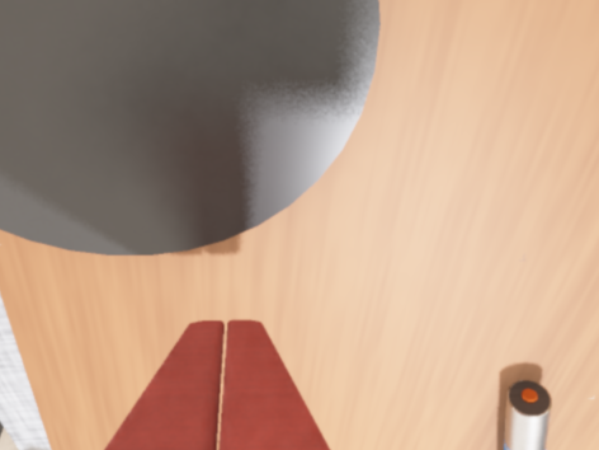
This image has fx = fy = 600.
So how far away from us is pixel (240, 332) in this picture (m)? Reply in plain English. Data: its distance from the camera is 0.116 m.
Based on your figure, 0.116 m.
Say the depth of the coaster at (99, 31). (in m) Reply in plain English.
0.088 m from the camera.
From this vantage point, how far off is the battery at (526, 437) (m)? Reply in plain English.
0.157 m.
